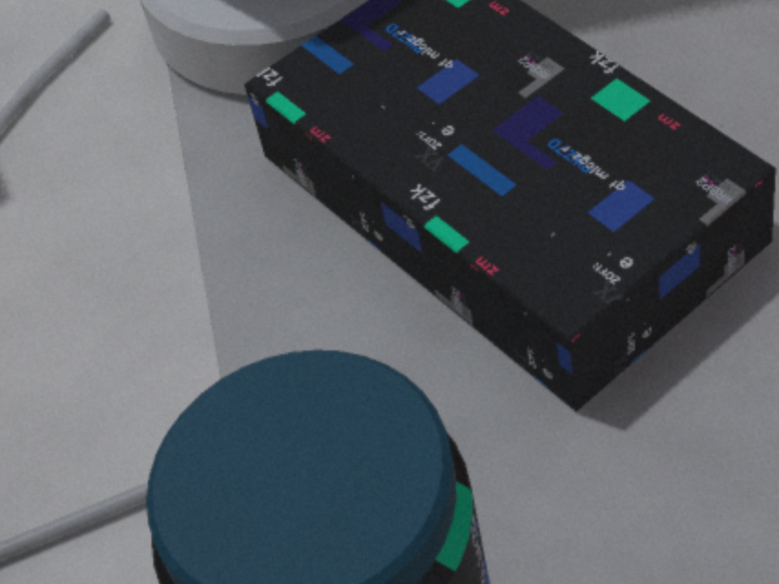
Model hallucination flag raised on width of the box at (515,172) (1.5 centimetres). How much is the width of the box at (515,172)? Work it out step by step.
Distance from the camera ≈ 59.3 cm
Opposite edges: (412, 278), (599, 51)
Span in the image = √((599 - 412)² + (278 - 51)²) = 294 px
Focal length ≈ 1680 px
Physical span = distance from the camera × span in the image / focal length = 59.3 × 294 / 1680 = 10.4 cm
